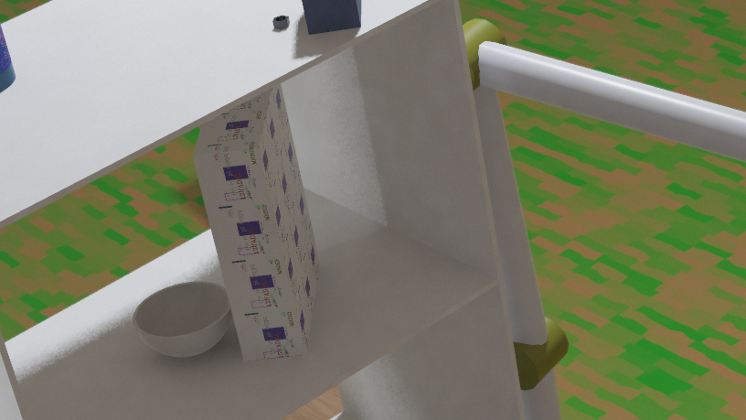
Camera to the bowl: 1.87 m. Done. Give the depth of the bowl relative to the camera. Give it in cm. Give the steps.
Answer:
Distance ~ 187.0 cm (given)
So the depth is 187.0 cm.
